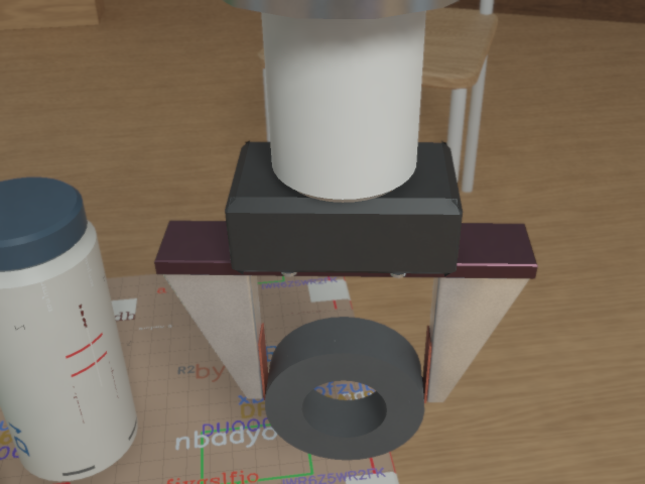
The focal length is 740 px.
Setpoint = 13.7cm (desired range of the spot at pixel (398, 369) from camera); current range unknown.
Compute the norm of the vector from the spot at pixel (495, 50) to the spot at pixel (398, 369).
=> 271.4cm
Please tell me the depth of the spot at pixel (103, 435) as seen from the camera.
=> 35.8cm
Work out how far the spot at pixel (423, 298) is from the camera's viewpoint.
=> 154.9cm
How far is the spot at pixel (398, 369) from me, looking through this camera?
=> 26.4cm
